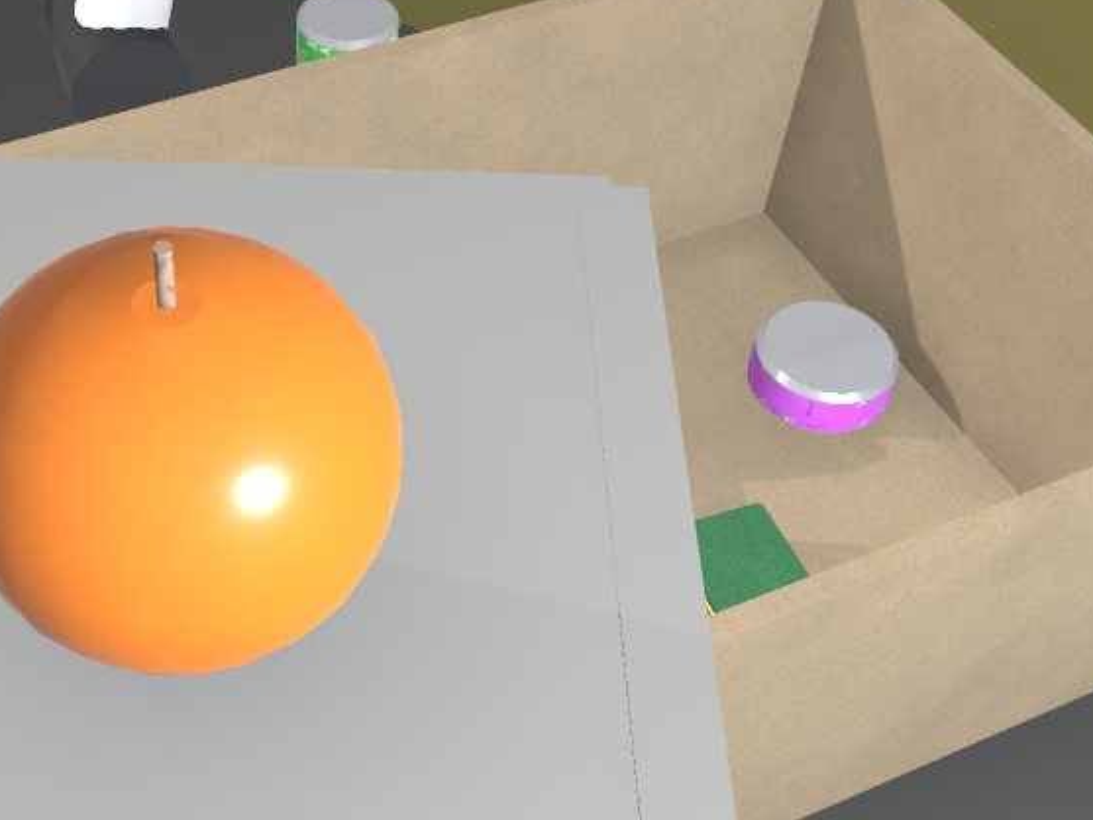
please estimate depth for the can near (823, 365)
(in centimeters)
102.9
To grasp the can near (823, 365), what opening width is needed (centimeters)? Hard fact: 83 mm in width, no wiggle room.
8.3
